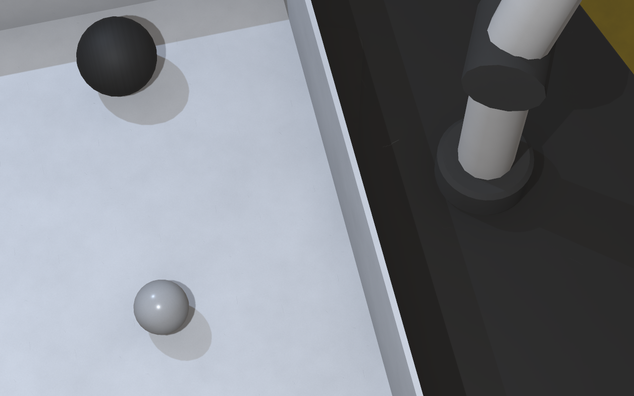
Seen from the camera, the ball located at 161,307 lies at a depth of 110.4 cm.
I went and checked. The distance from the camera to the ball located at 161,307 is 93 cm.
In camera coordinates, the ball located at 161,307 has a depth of 93 cm.
